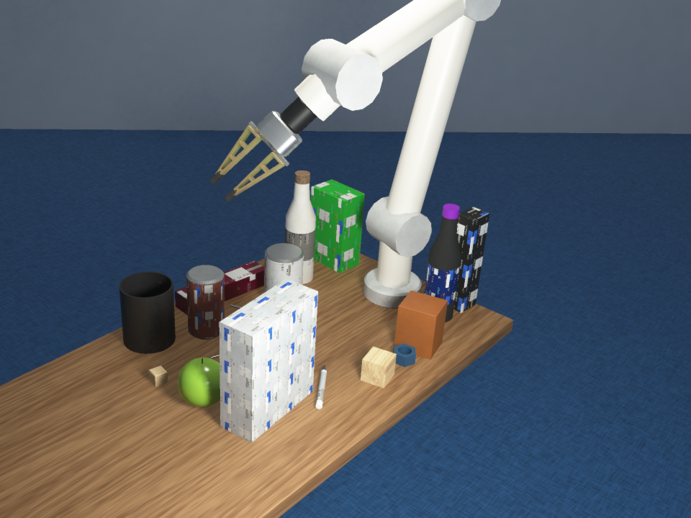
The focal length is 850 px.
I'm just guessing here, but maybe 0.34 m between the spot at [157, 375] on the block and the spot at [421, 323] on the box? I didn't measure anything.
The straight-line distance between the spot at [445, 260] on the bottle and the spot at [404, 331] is 0.16 m.
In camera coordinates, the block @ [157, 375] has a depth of 1.4 m.
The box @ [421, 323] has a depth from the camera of 1.5 m.
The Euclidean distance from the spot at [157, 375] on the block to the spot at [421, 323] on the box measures 0.46 m.
